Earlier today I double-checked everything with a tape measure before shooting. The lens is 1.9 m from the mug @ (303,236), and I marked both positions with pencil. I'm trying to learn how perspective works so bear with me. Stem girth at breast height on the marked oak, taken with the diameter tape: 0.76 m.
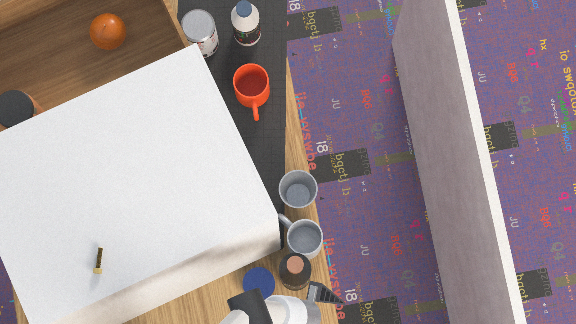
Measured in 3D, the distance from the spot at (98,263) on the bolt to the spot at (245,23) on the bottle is 0.53 m.
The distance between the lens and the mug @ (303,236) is 1.9 m.
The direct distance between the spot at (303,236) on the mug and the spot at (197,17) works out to 0.39 m.
